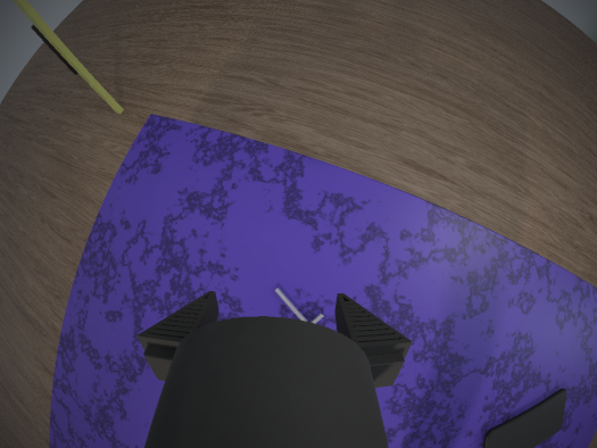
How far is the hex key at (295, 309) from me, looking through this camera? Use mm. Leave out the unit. 240
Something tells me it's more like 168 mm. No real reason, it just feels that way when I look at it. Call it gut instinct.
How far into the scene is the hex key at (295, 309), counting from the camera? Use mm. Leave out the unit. 240
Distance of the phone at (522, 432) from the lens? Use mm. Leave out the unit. 181
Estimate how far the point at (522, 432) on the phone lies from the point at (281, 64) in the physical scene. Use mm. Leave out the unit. 1703
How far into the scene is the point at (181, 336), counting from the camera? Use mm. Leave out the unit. 102
